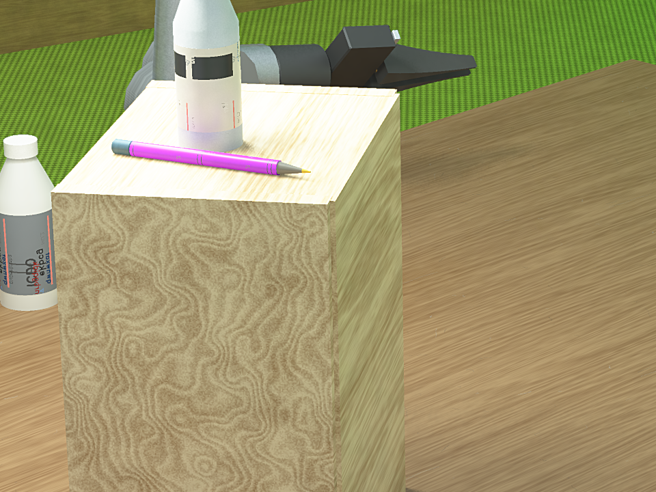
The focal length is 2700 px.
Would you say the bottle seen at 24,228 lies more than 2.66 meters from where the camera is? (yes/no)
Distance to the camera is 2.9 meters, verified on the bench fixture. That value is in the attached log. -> Yes.
